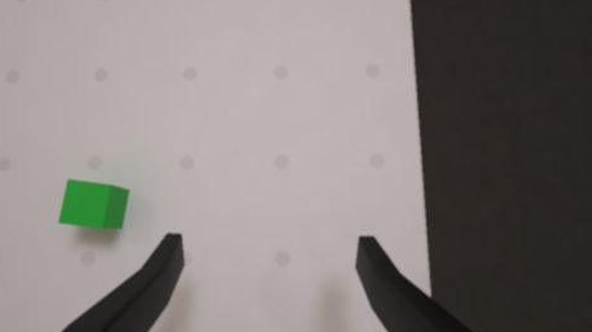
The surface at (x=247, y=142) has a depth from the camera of 194 millimetres.
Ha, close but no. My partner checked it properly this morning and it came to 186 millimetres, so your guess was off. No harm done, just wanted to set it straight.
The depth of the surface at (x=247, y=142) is 186 millimetres.
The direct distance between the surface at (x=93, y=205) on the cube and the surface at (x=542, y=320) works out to 1288 millimetres.
